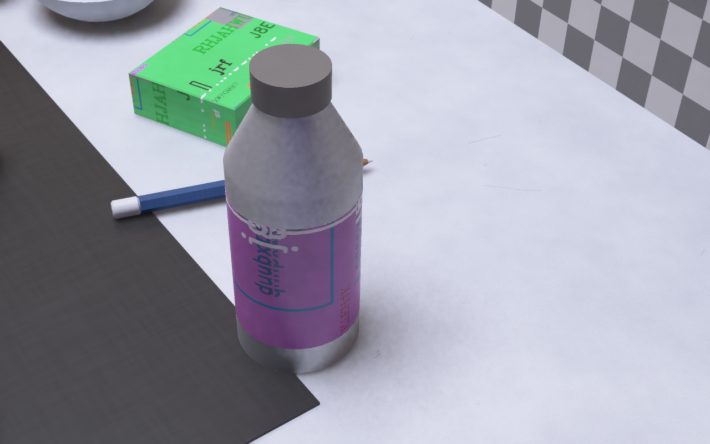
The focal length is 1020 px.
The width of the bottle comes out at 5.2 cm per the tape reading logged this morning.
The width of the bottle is 5.2 cm.
